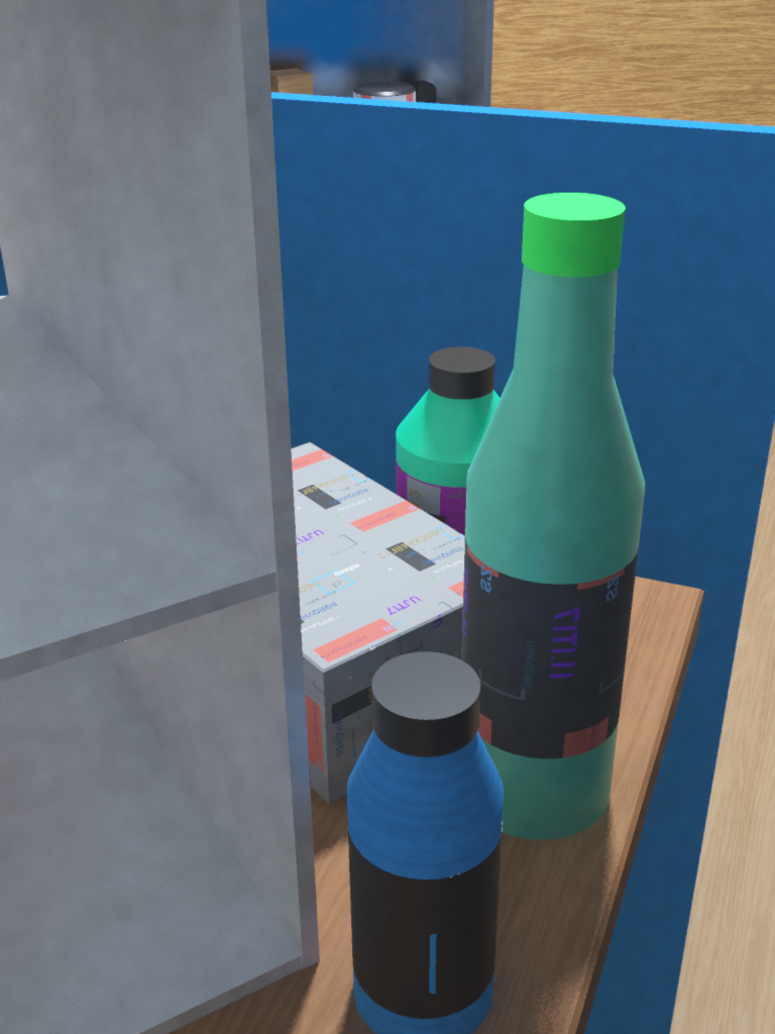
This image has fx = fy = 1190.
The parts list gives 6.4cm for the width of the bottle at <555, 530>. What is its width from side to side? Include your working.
Real span = 6.4 cm (from the question)
There's nothing to calculate: the width is 6.4 cm.
